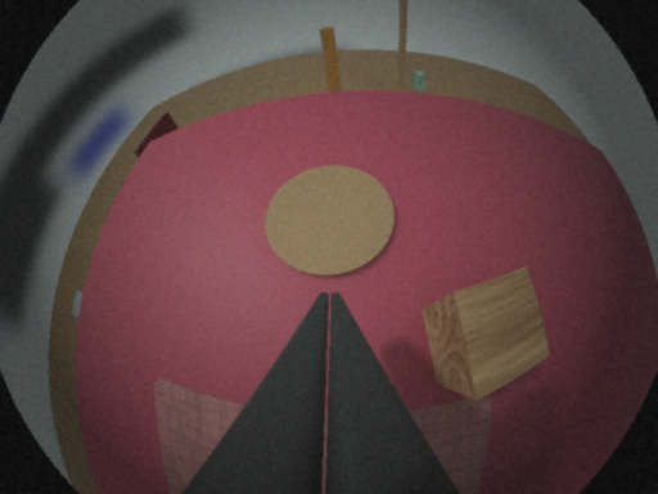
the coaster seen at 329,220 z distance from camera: 143mm
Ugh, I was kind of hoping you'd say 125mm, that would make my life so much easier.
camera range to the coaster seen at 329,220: 143mm
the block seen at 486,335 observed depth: 65mm
